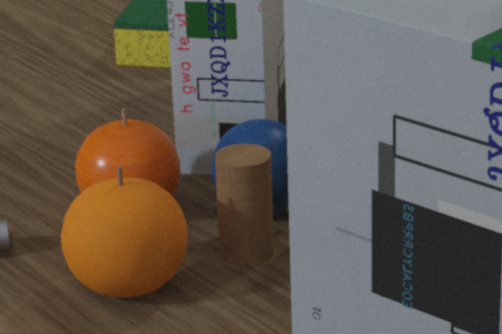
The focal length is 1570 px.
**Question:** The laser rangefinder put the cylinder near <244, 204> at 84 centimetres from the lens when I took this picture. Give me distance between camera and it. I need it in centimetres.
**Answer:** 84

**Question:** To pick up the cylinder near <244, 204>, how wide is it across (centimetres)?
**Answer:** 2.9

